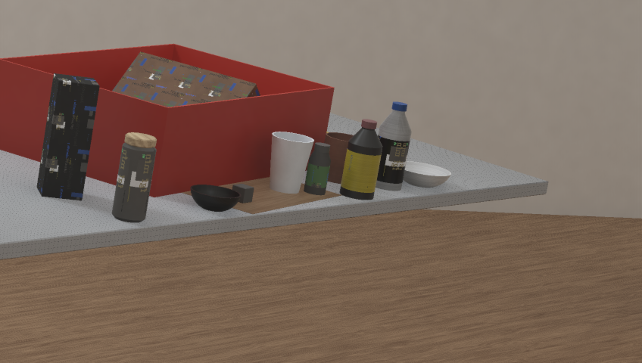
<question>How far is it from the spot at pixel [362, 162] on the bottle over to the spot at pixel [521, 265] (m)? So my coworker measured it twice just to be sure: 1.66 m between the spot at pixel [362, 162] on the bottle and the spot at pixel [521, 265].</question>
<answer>According to the information above, 1.66 m.</answer>
